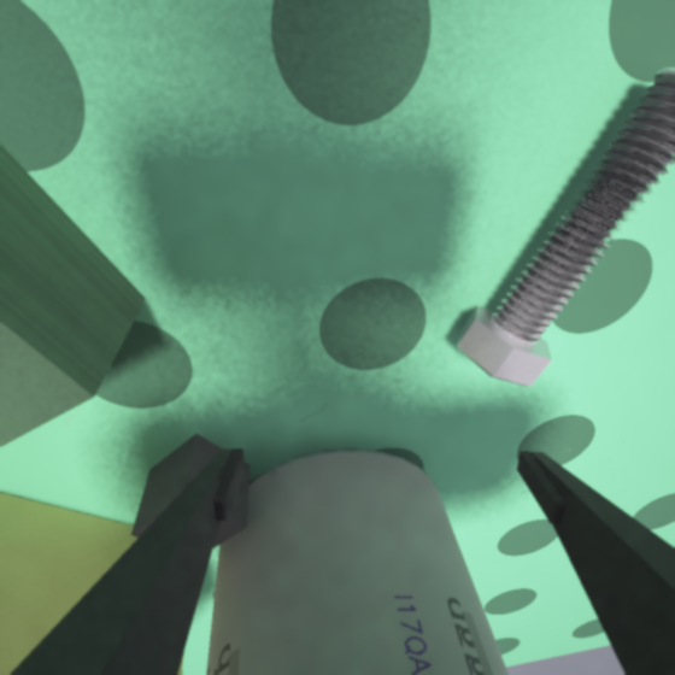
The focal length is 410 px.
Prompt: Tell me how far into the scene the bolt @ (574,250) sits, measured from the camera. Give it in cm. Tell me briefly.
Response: 8.4 cm or so.

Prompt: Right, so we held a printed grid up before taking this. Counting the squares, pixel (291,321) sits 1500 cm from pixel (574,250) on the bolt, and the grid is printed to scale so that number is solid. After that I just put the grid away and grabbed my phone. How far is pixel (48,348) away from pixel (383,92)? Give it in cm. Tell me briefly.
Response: Around 7 cm, point to point.

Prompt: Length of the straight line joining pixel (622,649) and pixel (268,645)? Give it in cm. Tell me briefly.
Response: Around 6.4 cm, point to point.

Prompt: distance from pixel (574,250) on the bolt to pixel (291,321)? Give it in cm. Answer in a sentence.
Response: It looks closer to 6.2 cm, so I'd double-check that 1500 cm.

